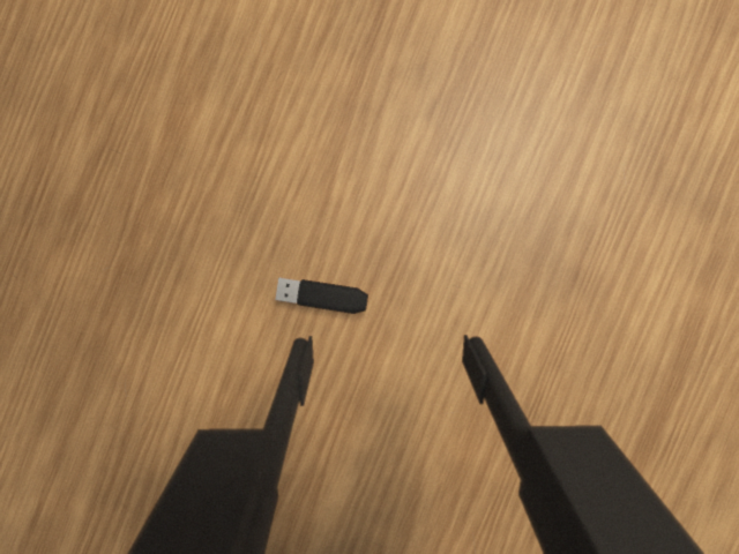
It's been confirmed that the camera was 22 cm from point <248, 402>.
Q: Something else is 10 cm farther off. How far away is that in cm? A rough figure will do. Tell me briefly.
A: It works out to 32 cm.
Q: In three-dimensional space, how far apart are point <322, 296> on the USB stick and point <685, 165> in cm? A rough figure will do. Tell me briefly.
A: Measured in 3D, the distance from point <322, 296> on the USB stick to point <685, 165> is 20 cm.
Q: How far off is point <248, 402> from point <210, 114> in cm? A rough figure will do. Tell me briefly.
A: In the real scene, point <210, 114> and point <248, 402> are separated by 16 cm, point to point.
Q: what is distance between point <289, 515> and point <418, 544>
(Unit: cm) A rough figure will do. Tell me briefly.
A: A string stretched from point <289, 515> to point <418, 544> would measure 7 cm.
